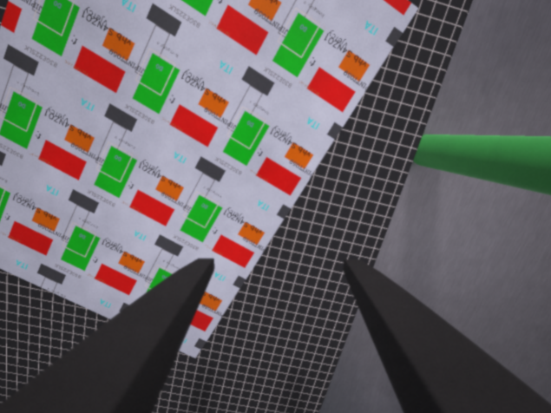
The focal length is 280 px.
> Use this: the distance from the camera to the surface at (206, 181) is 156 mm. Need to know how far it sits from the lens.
156 mm
